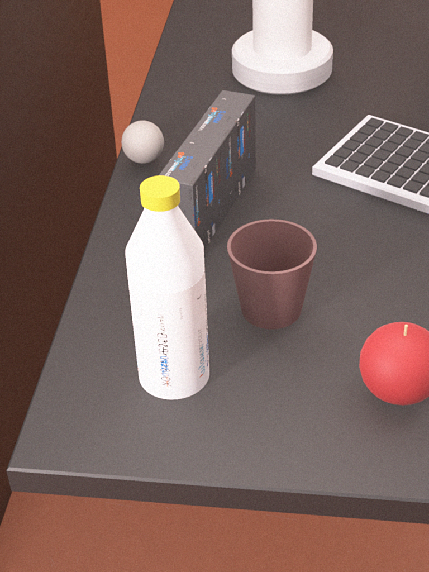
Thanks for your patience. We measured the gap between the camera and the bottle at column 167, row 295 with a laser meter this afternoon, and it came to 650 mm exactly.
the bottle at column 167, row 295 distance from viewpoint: 650 mm.
